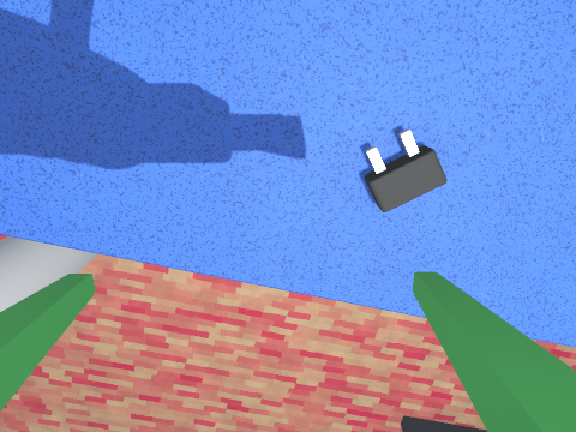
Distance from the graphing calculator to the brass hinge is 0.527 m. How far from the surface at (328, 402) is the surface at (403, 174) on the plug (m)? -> 1.233 m
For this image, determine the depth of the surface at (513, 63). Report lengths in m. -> 0.236 m
